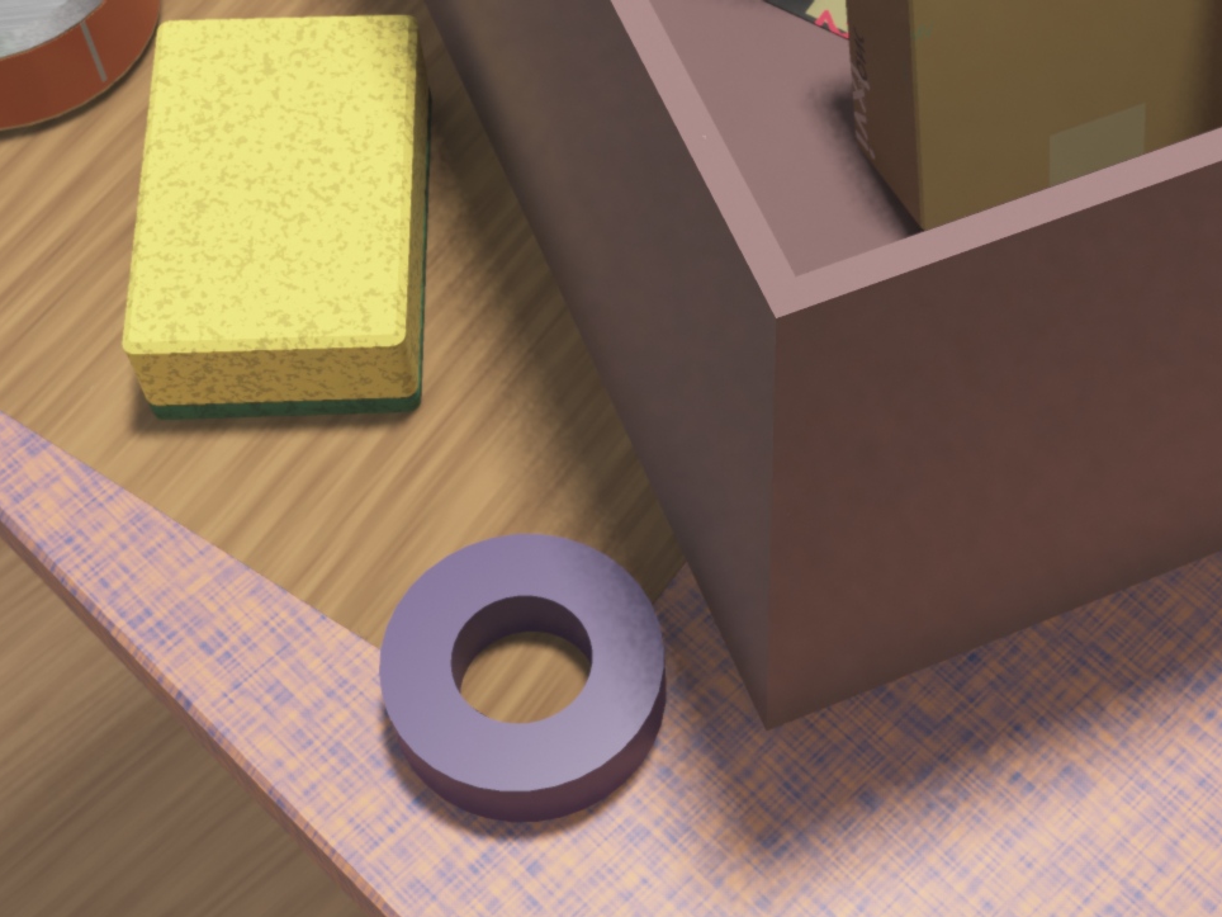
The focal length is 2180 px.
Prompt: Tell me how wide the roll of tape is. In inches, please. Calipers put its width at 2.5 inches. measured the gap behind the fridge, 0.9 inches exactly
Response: 2.5 inches

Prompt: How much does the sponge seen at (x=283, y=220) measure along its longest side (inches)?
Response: Approx. 4.2 inches

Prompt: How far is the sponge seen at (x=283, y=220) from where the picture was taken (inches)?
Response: Approx. 21.1 inches

